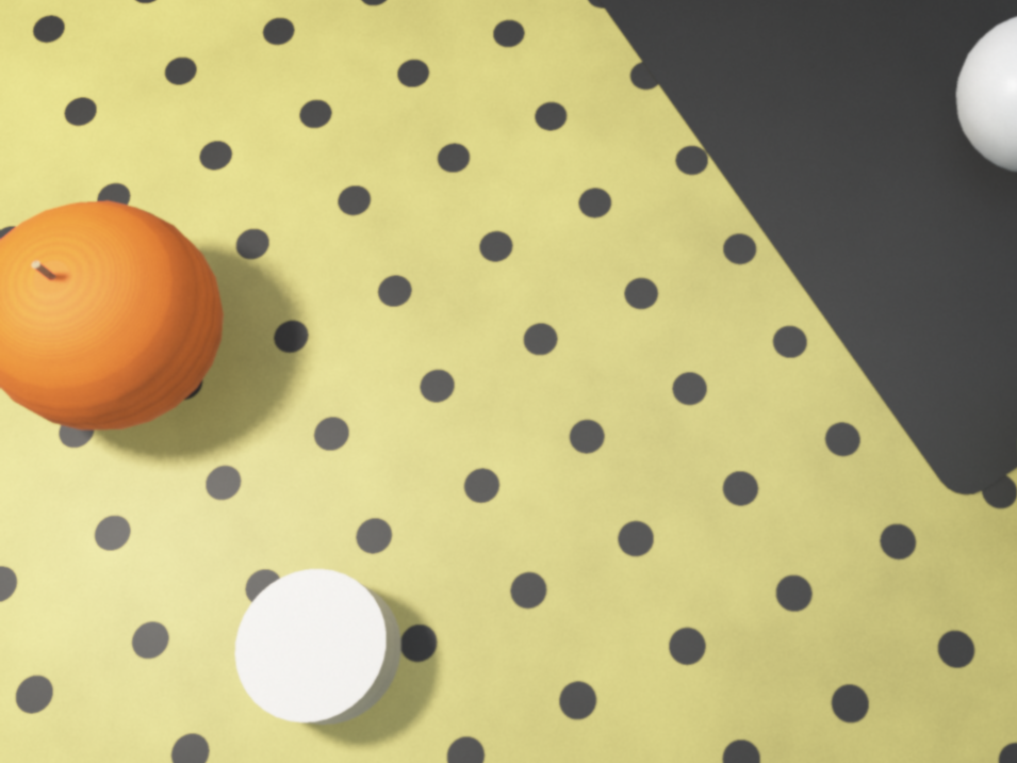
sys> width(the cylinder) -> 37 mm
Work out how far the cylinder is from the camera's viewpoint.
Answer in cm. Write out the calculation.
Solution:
Actual size ≈ 3.7 cm (given)
Edge pixels: (238, 635), (399, 658)
Apparent size = √((399 − 238)² + (658 − 635)²) = 163 px
Focal length ≈ 1260 px
Depth = focal length × actual size / apparent size = 1260 × 3.7 / 163 = 28.6 cm
